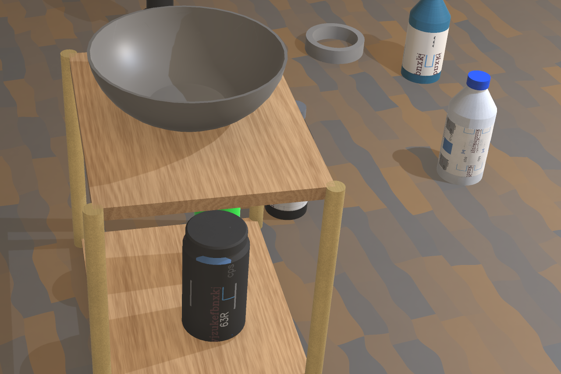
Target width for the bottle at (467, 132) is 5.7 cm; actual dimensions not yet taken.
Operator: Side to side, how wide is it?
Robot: The bottle at (467, 132): about 6.3 cm.
